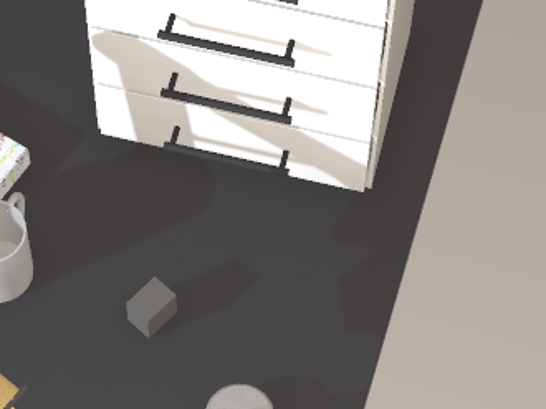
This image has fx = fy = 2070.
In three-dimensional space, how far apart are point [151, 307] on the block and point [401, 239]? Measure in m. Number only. 0.35
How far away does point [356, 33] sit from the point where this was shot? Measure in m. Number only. 2.39
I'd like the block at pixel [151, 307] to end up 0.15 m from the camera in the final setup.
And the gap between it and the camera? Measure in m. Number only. 2.59
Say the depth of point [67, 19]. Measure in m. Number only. 2.85
